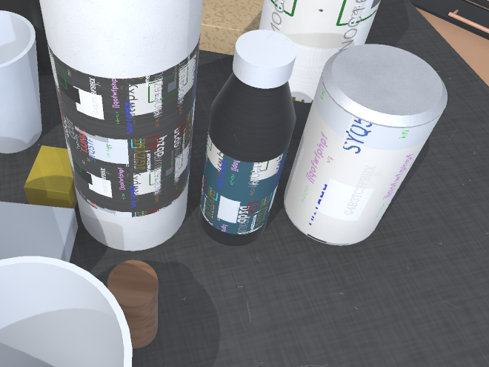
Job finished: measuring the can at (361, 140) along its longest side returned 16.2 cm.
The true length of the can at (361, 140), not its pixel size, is 16.2 cm.
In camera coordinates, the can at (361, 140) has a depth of 34.7 cm.
